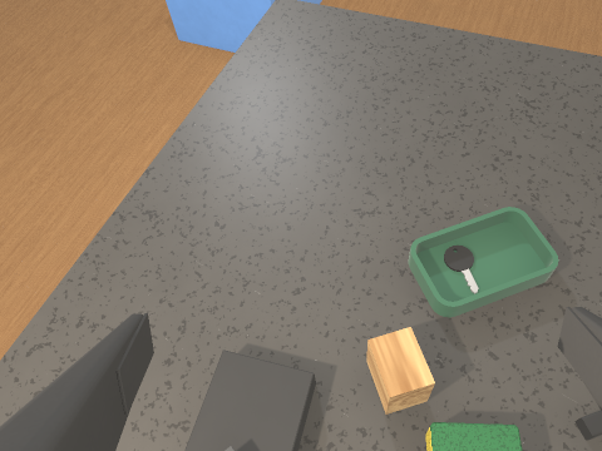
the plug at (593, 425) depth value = 14 in
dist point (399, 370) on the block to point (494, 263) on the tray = 6 in
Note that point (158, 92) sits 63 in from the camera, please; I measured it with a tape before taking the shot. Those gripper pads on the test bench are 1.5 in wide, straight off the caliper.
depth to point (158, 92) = 63 in
